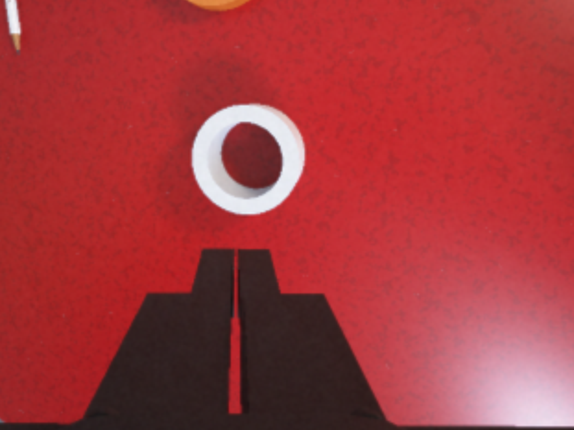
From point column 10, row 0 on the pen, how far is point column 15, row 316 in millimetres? 407
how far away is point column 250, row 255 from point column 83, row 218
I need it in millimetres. 429
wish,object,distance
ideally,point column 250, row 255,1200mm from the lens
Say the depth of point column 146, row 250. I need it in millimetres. 502
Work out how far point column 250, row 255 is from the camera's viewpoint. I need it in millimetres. 147
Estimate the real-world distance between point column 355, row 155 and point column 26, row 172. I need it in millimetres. 399
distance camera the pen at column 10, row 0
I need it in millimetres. 431
